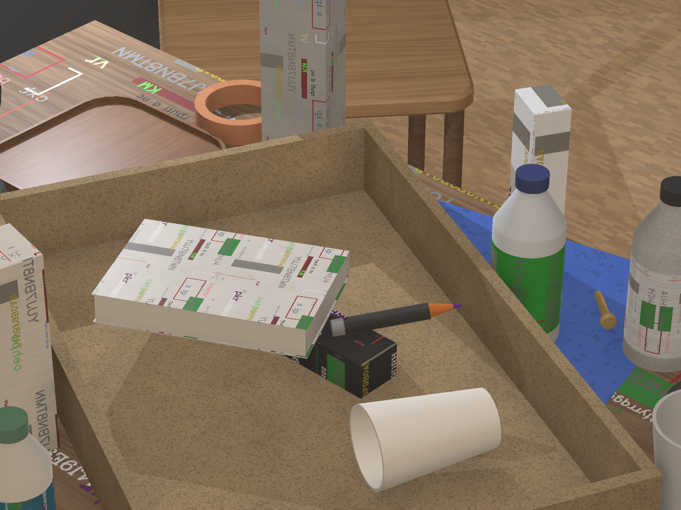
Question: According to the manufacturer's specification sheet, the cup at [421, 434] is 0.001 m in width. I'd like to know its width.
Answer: I think there's been a mix-up: it looks like 0.06 m, not 0.001 m.

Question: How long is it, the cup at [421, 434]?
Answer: 0.13 m.

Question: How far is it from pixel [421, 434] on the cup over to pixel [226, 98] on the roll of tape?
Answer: 0.68 m.

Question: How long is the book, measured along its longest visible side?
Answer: 0.21 m.

